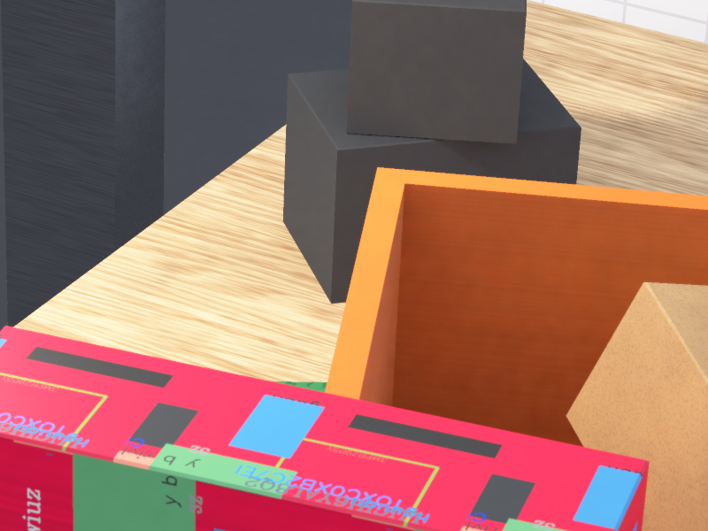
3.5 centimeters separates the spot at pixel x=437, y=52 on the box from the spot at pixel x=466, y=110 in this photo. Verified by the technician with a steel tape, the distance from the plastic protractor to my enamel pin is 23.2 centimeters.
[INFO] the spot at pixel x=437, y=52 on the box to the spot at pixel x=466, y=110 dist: 3.5 centimeters
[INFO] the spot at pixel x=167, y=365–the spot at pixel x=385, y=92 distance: 64.4 centimeters
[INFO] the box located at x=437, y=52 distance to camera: 138.5 centimeters
